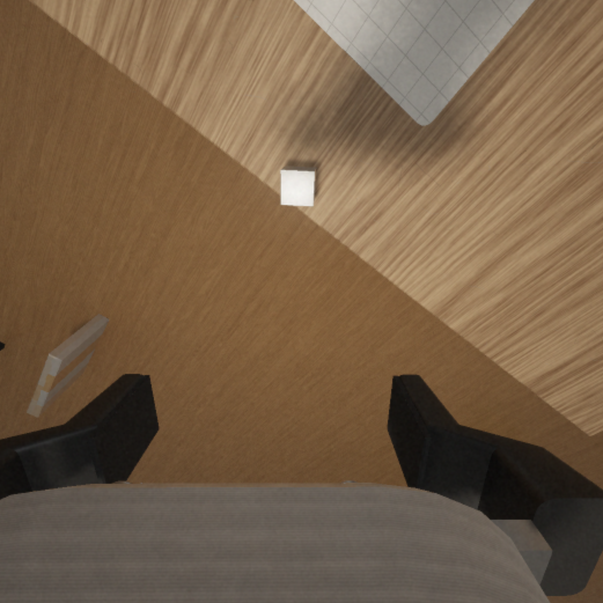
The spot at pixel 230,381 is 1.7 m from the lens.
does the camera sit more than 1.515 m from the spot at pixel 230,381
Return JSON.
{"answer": true}

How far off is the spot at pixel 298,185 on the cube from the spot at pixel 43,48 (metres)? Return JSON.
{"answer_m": 1.26}

